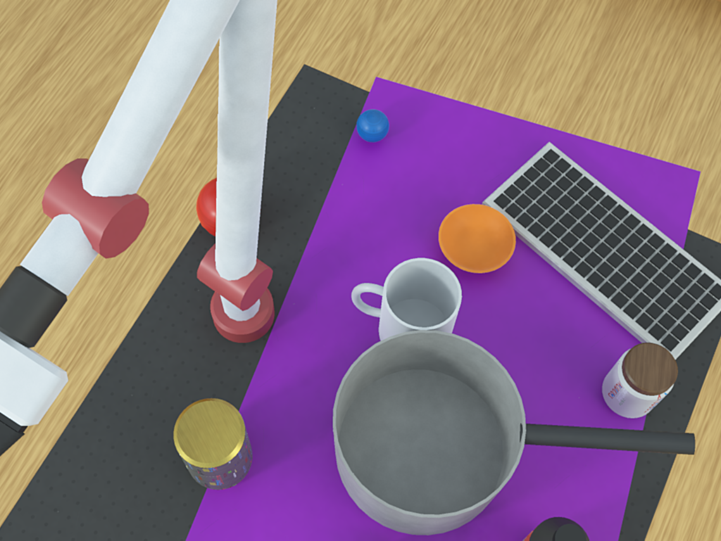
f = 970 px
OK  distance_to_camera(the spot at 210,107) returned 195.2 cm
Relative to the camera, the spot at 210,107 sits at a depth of 195.2 cm.
